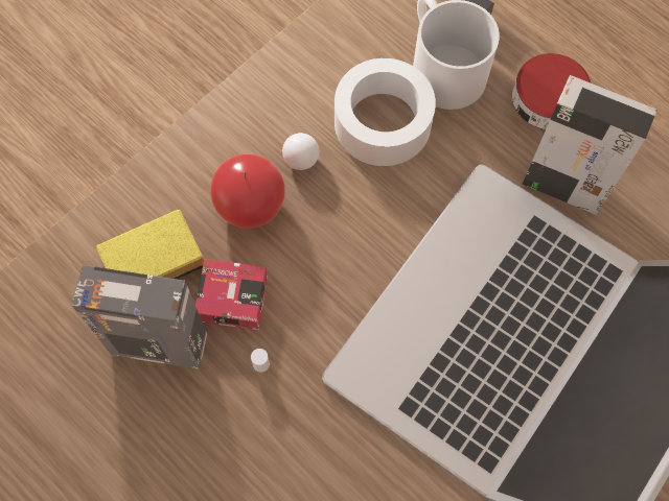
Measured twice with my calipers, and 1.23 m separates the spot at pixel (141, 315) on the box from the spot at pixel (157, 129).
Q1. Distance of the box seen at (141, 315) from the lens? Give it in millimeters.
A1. 963 mm

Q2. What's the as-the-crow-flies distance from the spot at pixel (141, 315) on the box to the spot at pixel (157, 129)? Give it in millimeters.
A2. 1230 mm

